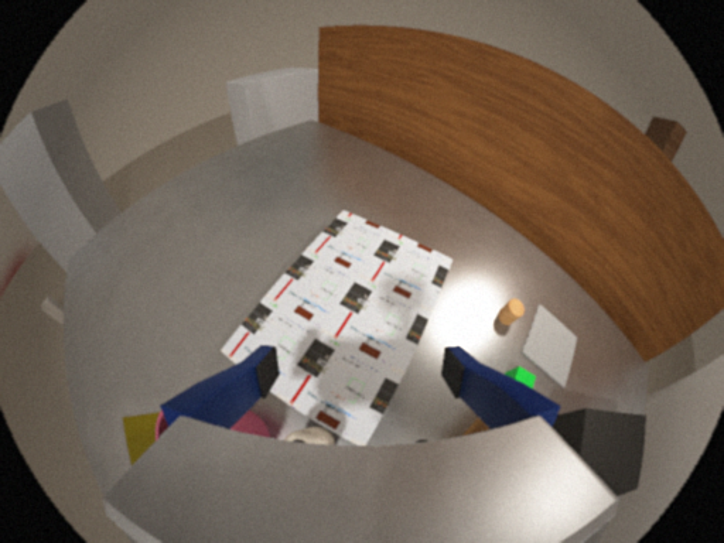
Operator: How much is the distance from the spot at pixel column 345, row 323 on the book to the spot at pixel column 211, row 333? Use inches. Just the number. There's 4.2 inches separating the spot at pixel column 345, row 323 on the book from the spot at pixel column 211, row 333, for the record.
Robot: 4.2
